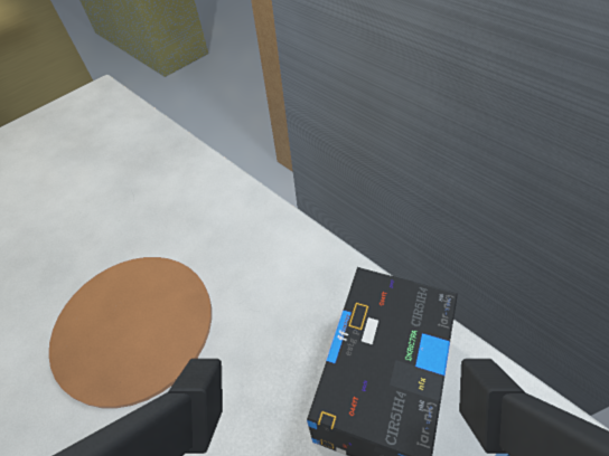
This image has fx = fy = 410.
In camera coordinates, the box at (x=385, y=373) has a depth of 0.17 m.
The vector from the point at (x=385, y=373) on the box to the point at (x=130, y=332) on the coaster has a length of 0.15 m.
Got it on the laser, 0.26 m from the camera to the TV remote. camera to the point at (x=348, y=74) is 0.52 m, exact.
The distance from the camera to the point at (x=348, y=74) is 0.52 m.
